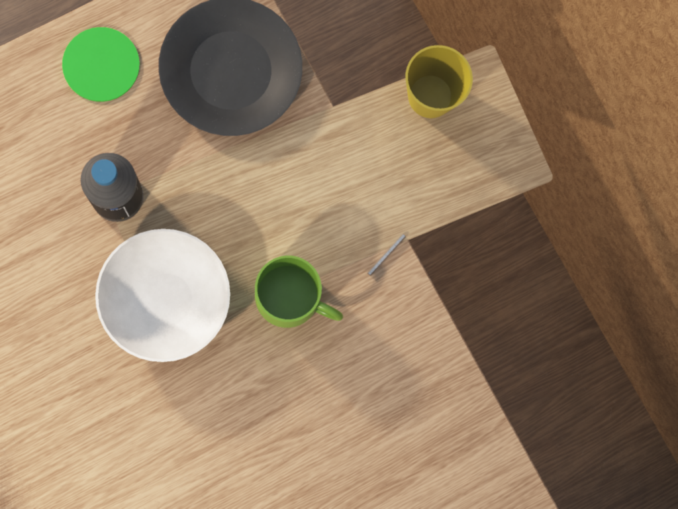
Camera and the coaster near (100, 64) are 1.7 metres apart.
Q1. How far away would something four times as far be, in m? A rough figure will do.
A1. 6.8 metres

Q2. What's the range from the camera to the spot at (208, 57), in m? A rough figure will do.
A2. Approx. 1.7 metres

